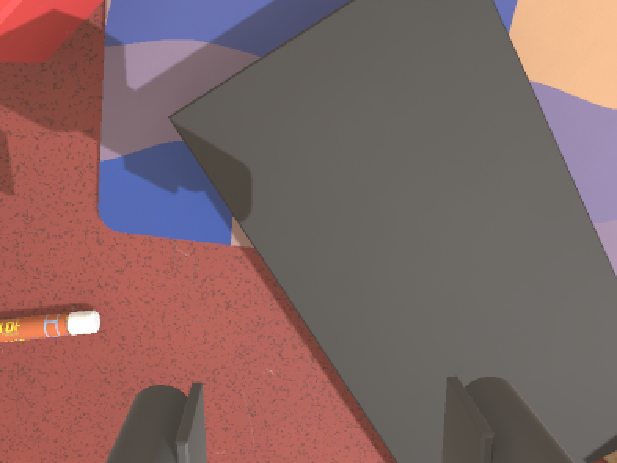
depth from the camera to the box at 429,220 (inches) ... 8
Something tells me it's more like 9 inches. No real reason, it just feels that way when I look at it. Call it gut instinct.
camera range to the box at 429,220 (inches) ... 8
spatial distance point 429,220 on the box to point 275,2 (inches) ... 4
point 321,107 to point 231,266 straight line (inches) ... 3
